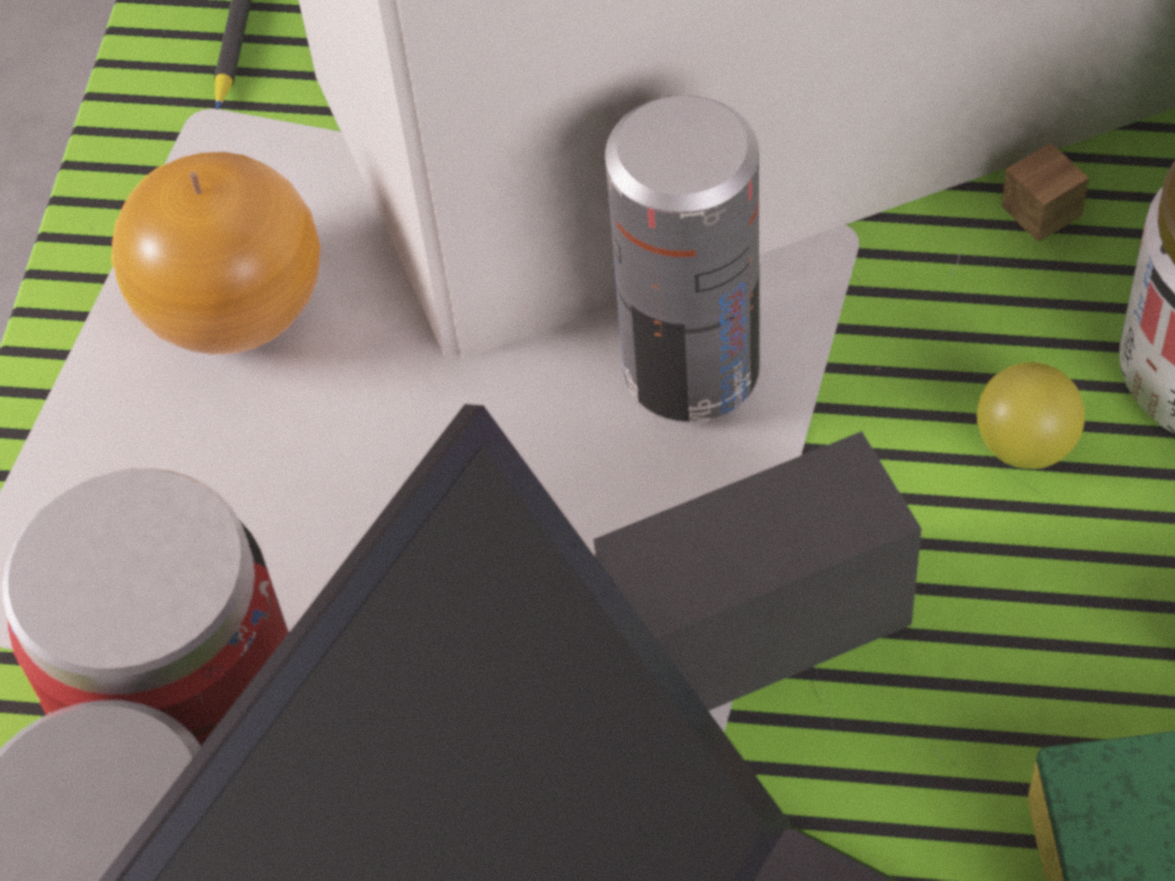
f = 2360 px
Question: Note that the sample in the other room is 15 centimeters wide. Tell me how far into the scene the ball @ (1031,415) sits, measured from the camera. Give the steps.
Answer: Actual size ≈ 3.9 cm
Edges: (978, 415), (1084, 415)
Apparent size = 1084 - 978 = 106 px
Depth = focal length × actual size / apparent size = 2360 × 3.9 / 106 = 86.8 cm
